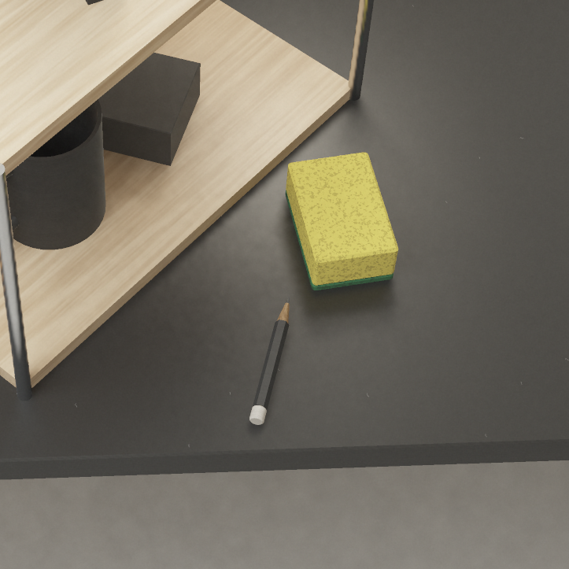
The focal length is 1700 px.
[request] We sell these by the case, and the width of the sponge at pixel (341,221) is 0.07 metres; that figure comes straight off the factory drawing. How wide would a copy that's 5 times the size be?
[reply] 0.35 metres
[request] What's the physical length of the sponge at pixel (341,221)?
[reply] 0.1 metres
